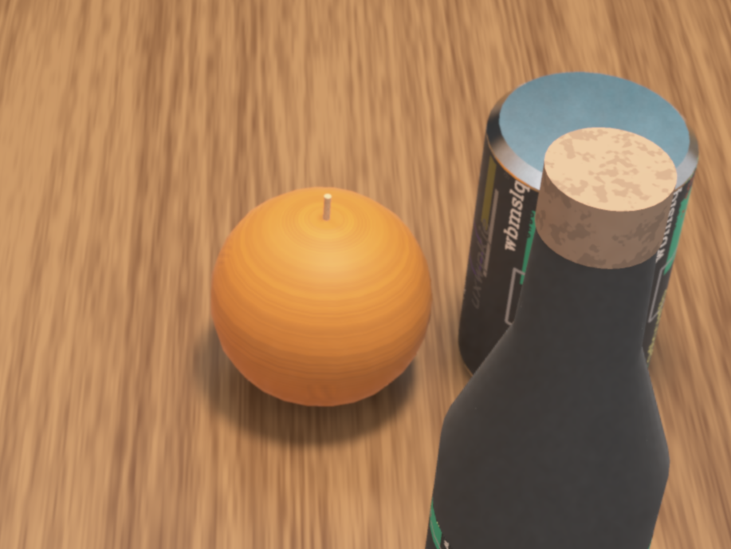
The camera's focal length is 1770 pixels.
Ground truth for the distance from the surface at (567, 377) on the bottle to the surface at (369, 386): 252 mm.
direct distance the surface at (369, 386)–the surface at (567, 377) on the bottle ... 252 mm
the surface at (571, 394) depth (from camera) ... 502 mm
